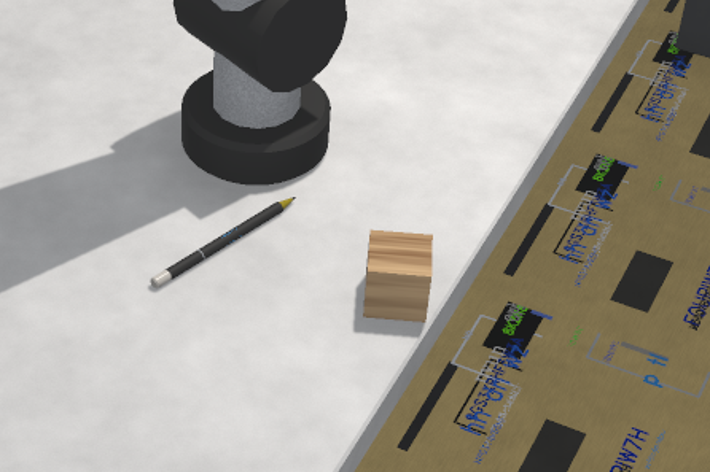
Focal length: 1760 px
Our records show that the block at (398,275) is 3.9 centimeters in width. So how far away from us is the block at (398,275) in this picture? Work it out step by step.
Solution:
Actual span ≈ 3.9 cm (given)
Endpoints: (367, 273), (431, 278)
Span in the image = √((431 - 367)² + (278 - 273)²) = 64 px
Depth = focal length × actual span / span in the image = 1760 × 3.9 / 64 = 107.2 cm
